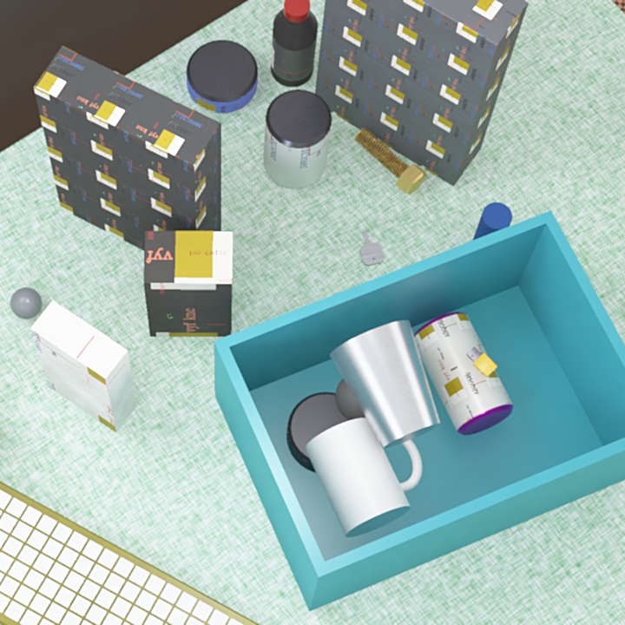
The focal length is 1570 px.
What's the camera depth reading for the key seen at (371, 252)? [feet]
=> 5.9 ft
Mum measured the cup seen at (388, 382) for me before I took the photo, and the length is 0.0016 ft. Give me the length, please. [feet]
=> About 0.4 ft, going by the photo. Is 0.0016 ft a typo?
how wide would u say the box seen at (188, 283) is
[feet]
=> 0.3 ft
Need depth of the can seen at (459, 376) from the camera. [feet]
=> 5.5 ft
